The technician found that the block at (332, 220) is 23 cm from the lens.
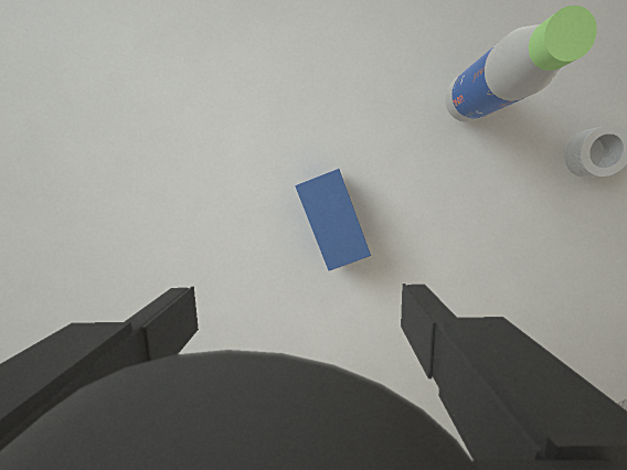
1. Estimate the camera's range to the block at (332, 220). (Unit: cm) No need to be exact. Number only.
23
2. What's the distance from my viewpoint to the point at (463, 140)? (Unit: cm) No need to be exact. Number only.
25
